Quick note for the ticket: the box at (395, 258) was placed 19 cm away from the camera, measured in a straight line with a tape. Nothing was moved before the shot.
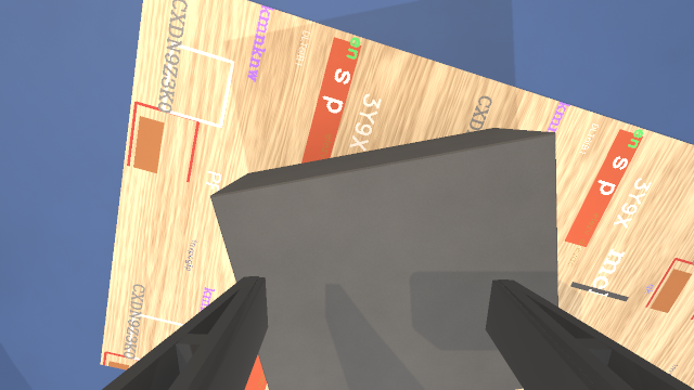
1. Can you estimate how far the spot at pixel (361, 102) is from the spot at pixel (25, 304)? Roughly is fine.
I get 35 cm.
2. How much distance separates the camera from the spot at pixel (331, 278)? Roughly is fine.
19 cm.
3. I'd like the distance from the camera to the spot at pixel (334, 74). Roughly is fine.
23 cm.
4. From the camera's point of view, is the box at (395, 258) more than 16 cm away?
Yes
